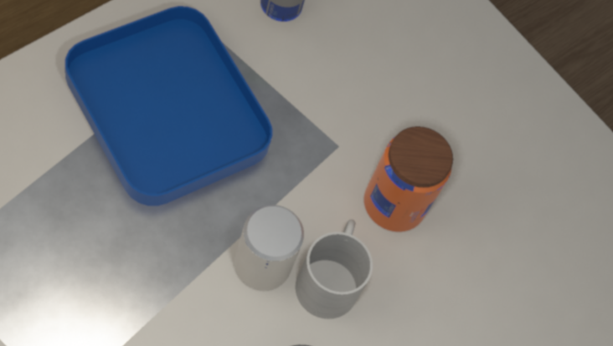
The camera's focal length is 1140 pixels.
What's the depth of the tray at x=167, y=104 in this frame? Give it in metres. The tray at x=167, y=104 is at a depth of 1.55 meters.
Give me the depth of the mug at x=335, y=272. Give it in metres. The mug at x=335, y=272 is at a depth of 1.48 meters.
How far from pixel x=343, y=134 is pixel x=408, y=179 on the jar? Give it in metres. Measured point to point, pixel x=408, y=179 on the jar and pixel x=343, y=134 are 0.21 meters apart.
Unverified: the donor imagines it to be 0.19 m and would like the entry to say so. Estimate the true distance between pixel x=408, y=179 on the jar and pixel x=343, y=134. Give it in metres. The segment joining pixel x=408, y=179 on the jar and pixel x=343, y=134 has a length of 0.21 meters.
